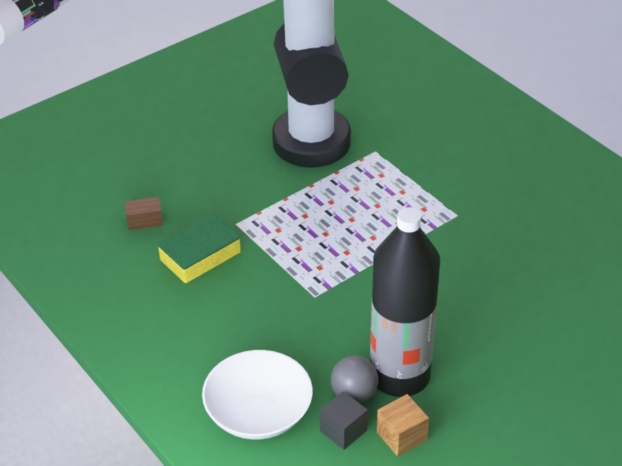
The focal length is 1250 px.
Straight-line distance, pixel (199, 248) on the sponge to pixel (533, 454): 0.6 metres.
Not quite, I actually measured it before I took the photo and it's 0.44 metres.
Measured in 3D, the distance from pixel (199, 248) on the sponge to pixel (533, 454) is 0.44 metres.
